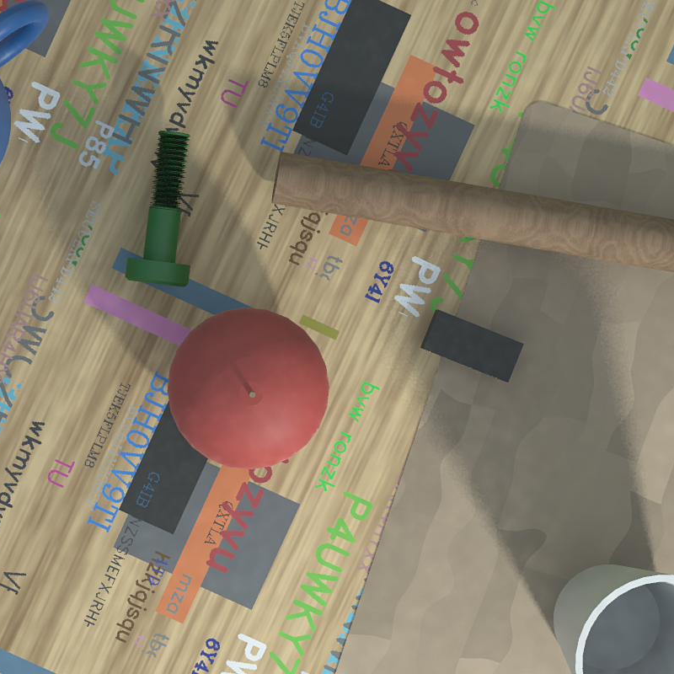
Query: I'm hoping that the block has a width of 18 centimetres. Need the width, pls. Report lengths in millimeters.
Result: 20 millimetres
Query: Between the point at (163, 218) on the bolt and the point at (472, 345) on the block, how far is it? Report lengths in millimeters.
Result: 161 millimetres
